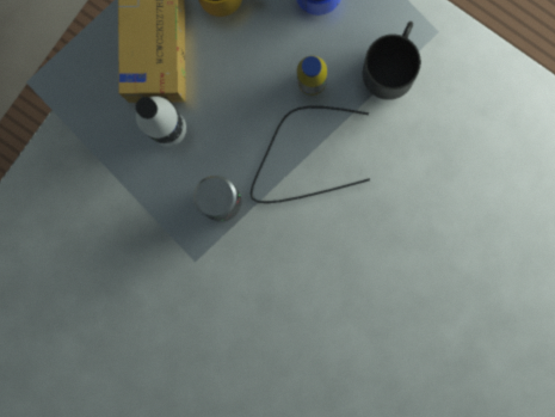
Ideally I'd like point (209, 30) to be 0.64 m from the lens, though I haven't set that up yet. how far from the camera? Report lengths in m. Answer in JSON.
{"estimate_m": 1.8}
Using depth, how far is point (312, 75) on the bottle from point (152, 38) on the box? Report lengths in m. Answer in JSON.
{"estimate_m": 0.26}
